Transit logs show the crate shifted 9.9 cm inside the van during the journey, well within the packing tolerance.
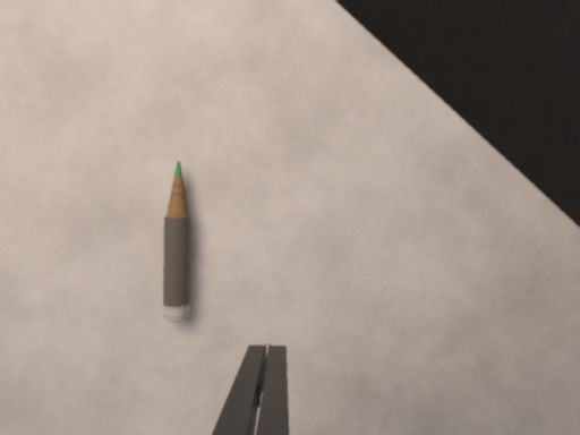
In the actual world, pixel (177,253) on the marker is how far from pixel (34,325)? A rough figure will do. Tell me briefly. Straight line: 12 cm.
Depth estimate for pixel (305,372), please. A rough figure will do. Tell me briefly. About 25 cm.
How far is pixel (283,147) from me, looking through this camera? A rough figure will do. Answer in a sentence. It's 23 cm away.
